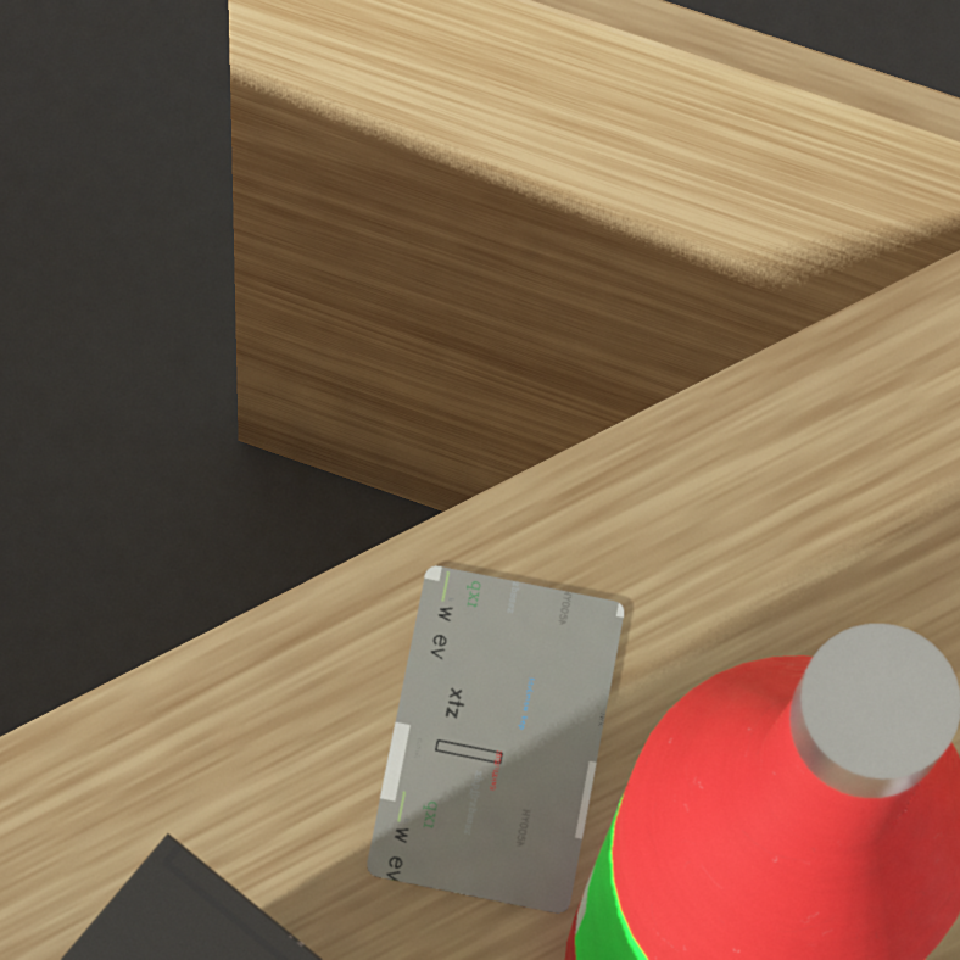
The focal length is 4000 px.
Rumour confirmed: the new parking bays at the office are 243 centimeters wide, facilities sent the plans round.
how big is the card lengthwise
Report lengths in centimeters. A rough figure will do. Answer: 9 centimeters.
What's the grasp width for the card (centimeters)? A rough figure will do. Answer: 5 centimeters.
